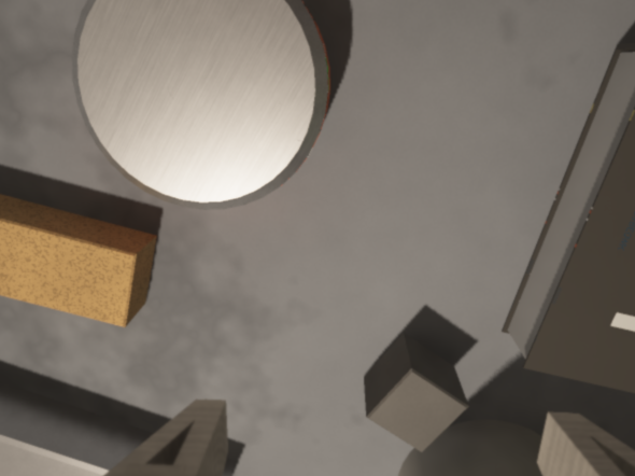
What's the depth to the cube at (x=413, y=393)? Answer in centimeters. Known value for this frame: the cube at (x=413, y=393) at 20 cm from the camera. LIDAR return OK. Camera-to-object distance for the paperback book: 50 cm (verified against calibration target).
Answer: 20
